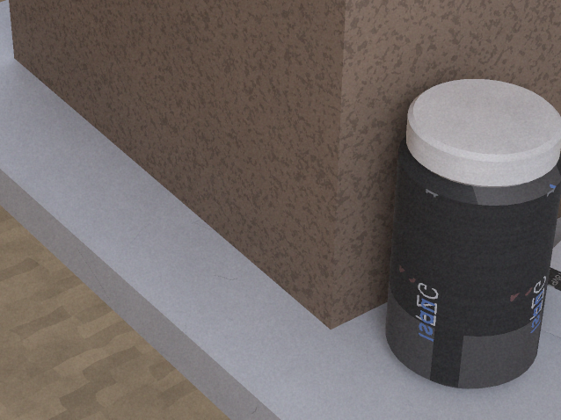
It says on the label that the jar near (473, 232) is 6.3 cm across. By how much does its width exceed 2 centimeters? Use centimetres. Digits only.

4.3

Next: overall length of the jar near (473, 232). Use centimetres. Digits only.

12.8

